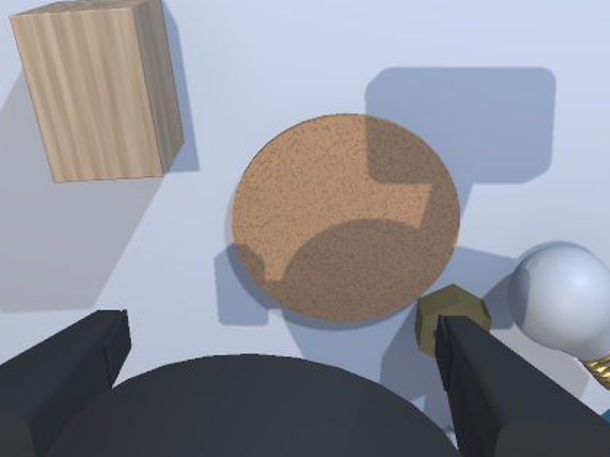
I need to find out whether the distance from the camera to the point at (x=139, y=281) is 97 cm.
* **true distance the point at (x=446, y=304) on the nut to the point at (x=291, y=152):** 10 cm.
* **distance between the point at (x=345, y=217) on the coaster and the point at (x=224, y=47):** 9 cm.
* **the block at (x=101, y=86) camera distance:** 21.9 cm.
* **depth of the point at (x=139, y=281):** 30.3 cm.
